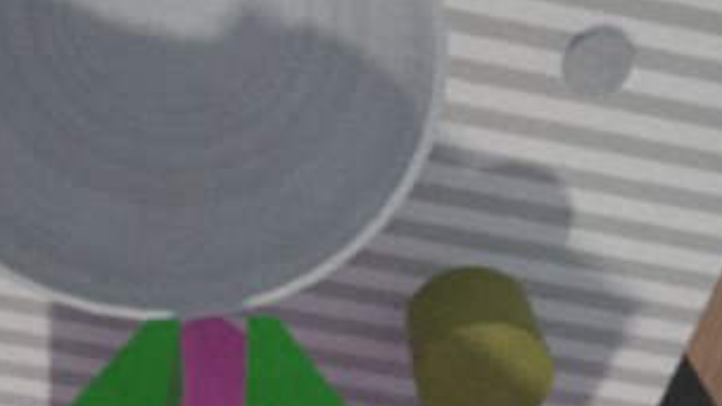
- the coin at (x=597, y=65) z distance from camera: 272 mm
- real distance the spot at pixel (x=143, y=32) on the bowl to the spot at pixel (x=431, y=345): 128 mm
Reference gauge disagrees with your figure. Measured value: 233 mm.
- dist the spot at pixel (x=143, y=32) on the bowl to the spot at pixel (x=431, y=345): 233 mm
